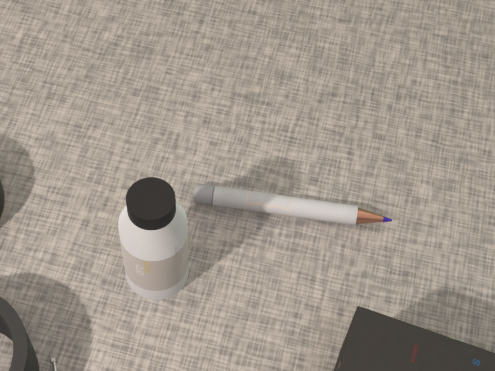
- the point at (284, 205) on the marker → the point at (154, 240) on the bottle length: 12.8 cm
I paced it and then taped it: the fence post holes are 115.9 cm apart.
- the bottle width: 4.3 cm
